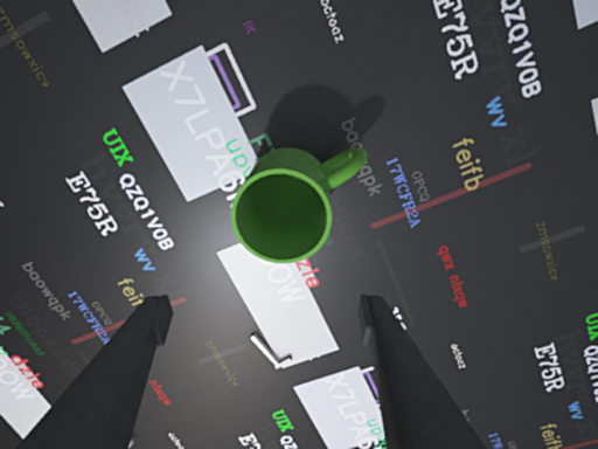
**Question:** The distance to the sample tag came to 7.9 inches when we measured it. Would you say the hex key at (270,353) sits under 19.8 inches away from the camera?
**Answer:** yes

